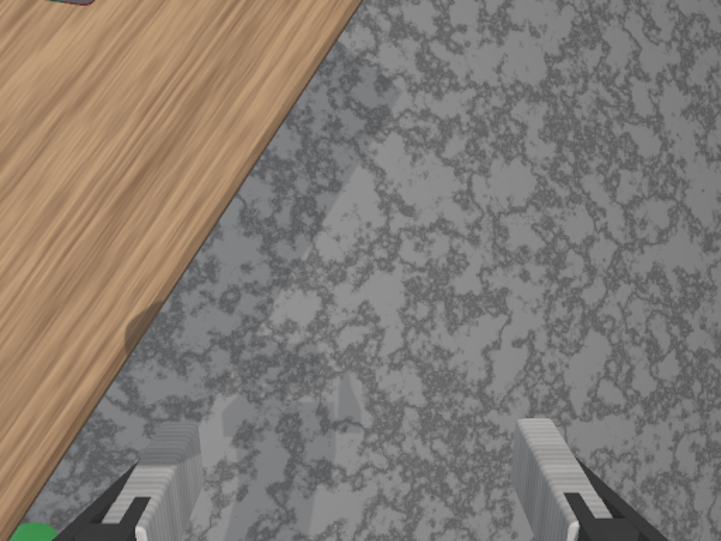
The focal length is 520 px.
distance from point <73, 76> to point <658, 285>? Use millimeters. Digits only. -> 1359
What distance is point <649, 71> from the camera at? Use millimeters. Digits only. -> 1259
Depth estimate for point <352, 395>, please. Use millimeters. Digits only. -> 992
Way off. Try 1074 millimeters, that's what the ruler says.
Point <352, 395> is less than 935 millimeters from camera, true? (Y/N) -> N
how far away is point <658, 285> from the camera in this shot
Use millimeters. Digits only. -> 1342
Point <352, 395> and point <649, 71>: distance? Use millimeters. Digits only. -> 1127
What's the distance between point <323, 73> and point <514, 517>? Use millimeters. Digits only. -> 1056
